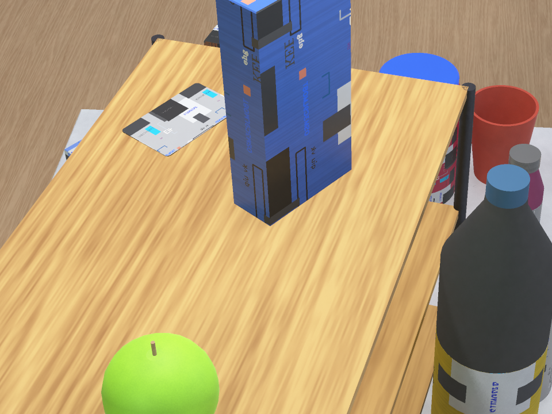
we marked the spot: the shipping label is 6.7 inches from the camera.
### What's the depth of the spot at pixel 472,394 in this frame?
Approx. 36.4 inches.

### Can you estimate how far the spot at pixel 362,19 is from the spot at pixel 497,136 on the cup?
Approx. 68.2 inches.

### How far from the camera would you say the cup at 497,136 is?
Approx. 49.3 inches.

